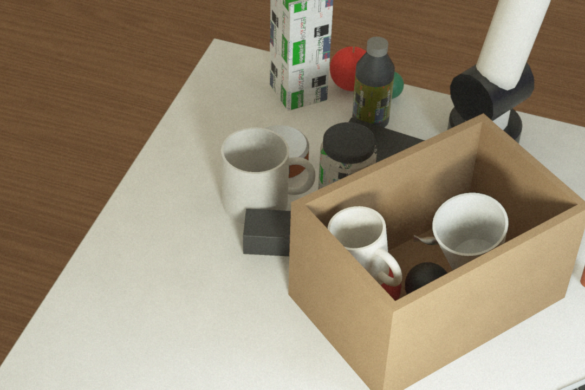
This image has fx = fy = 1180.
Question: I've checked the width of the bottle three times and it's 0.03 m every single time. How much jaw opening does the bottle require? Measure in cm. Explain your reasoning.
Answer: True size ≈ 3.0 cm (from the question)
So the width is 3.0 cm.
